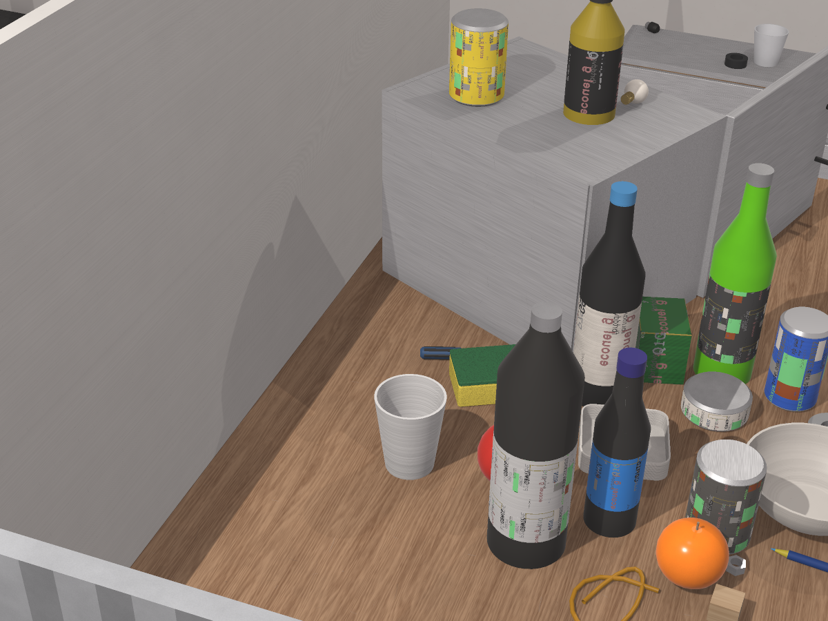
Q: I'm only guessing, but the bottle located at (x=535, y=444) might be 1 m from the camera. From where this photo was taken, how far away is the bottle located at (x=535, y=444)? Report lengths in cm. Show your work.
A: Actual size: about 8.6 cm
Edges: (493, 430), (578, 440)
Size in the image = sqrt((578 - 493)^2 + (440 - 430)^2) = 86 px
Focal length: about 1230 px
Distance = focal length * actual size / size in the image = 1230 * 8.6 / 86 = 123.0 cm
